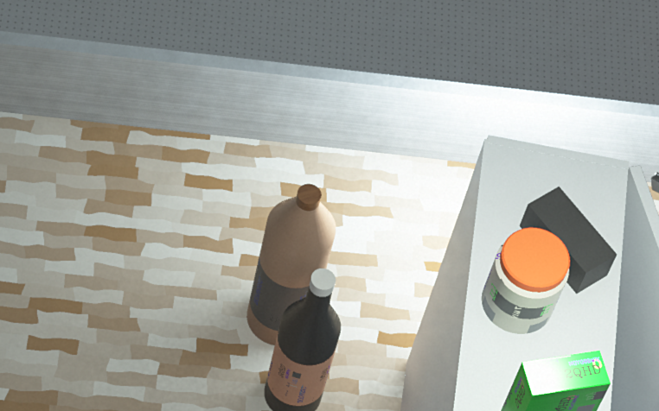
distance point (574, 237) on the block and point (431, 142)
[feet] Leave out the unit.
2.4
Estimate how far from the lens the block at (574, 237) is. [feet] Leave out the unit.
8.4
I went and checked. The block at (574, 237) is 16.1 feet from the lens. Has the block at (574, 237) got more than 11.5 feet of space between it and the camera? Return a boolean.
true
